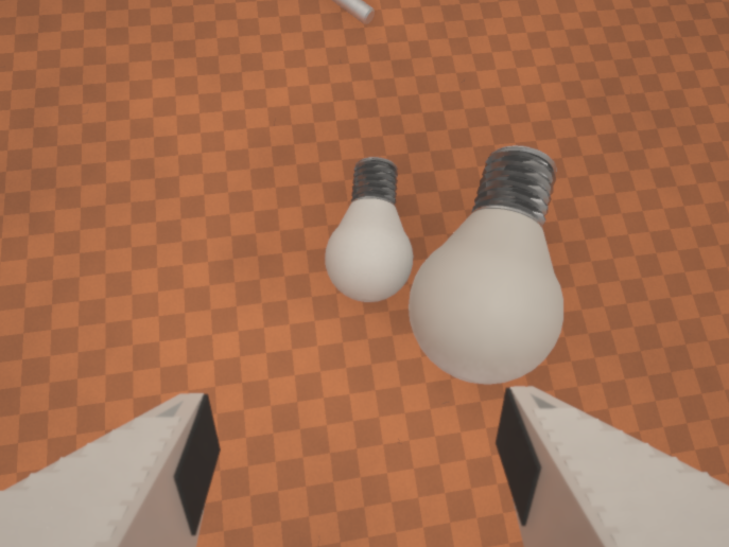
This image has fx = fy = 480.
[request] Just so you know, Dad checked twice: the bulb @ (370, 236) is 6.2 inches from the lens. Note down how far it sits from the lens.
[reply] 6.2 inches
